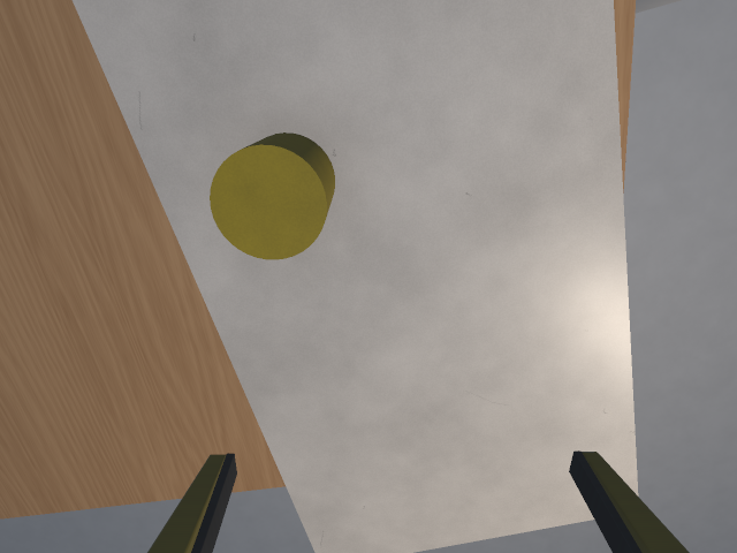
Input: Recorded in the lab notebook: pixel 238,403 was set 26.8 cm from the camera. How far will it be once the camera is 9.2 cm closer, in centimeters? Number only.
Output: 17.6
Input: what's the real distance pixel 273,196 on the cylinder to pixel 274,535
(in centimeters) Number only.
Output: 138.9
